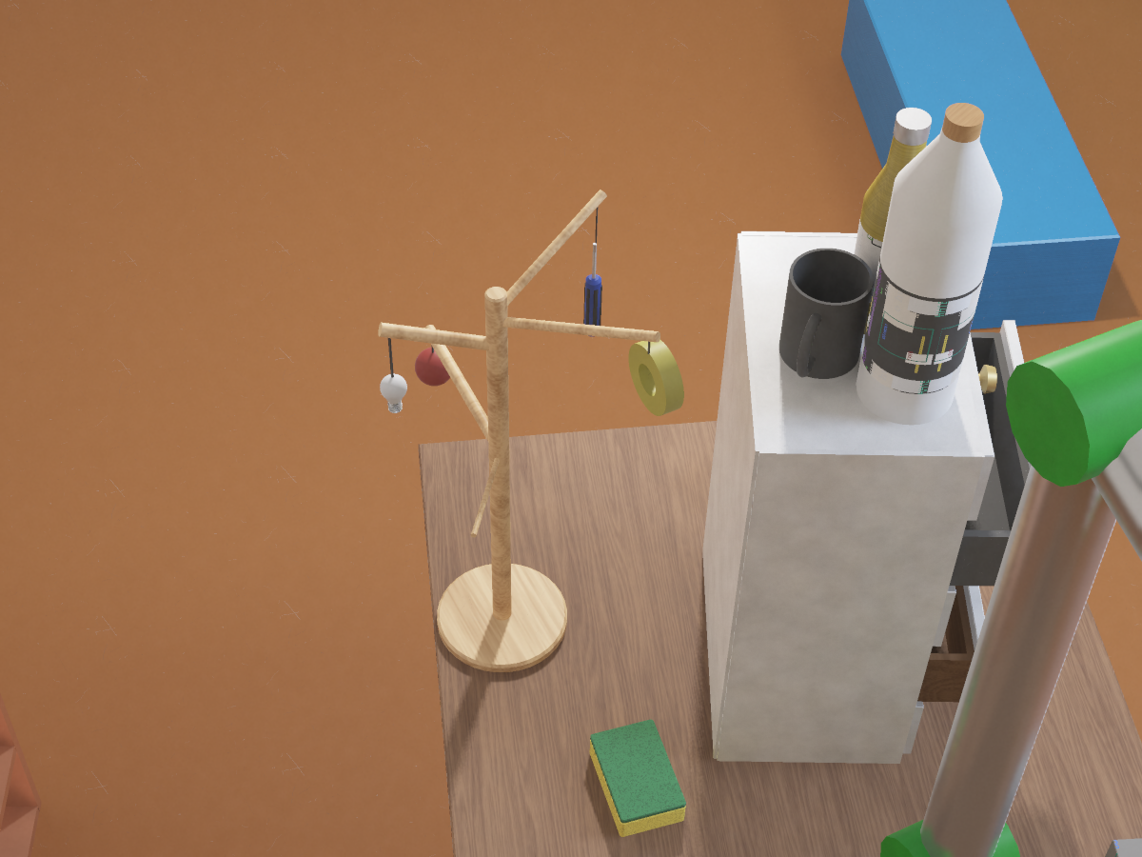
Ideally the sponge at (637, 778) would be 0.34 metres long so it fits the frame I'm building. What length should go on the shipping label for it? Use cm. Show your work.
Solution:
Depth ≈ 192.9 cm
Edges: (619, 728), (656, 827)
Apparent span = √((656 - 619)² + (827 - 728)²) = 106 px
Focal length ≈ 1830 px
True span = depth × apparent span / focal length = 192.9 × 106 / 1830 = 11.2 cm
